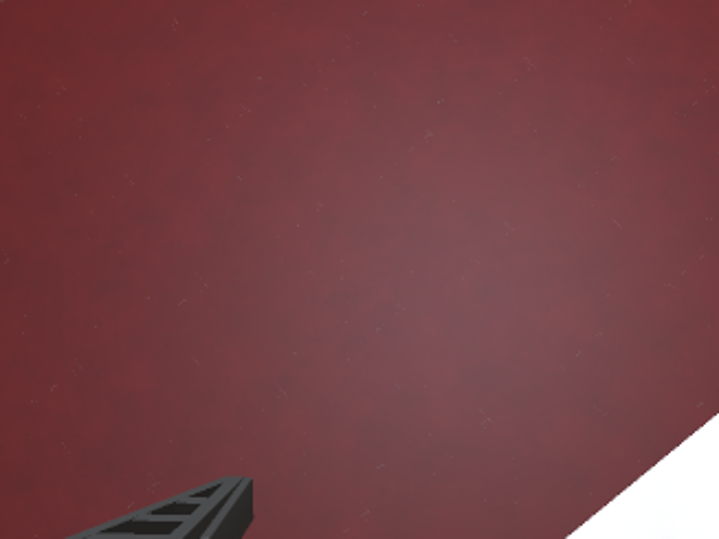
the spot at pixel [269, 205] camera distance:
1242 millimeters.
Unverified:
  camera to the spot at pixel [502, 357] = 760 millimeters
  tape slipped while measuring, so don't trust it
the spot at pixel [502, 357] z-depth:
1134 millimeters.
